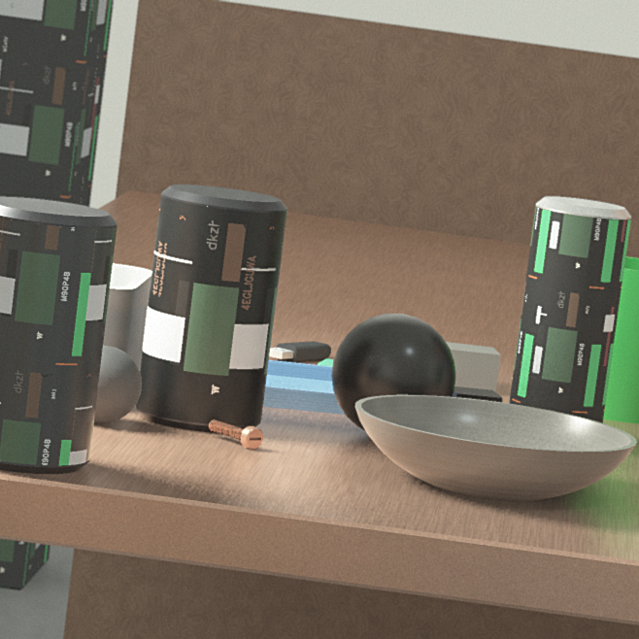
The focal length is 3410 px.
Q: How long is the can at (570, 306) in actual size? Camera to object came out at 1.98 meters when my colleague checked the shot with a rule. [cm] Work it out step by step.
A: Distance from the camera ≈ 198.0 cm (your figure)
Endpoints: (555, 411), (585, 199)
Apparent size = √((585 - 555)² + (411 - 199)²) = 214 px
Actual size = distance from the camera × apparent size / focal length = 198.0 × 214 / 3410 = 12.4 cm
